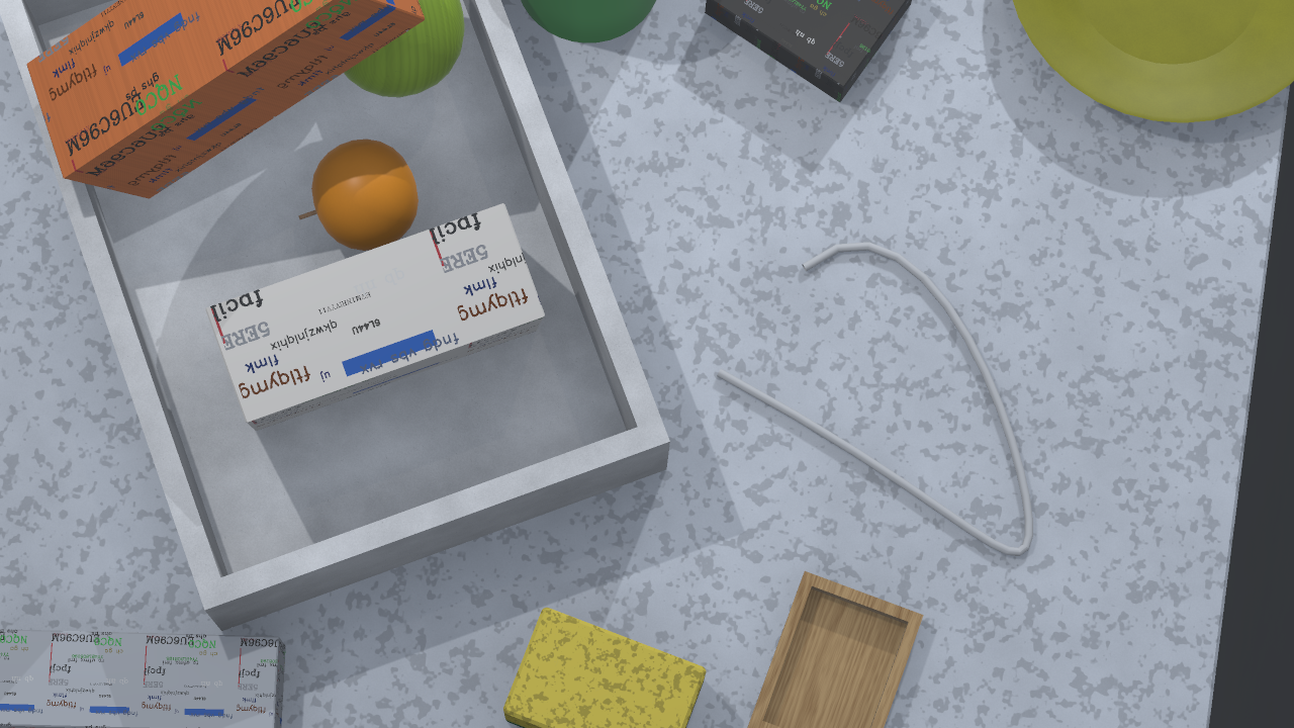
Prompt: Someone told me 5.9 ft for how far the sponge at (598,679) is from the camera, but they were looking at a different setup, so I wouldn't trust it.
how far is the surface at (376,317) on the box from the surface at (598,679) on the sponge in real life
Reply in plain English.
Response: The direct distance between the surface at (598,679) on the sponge and the surface at (376,317) on the box works out to 0.7 ft.

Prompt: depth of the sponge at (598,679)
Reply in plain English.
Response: The distance between the lens and the sponge at (598,679) is 5.2 ft.

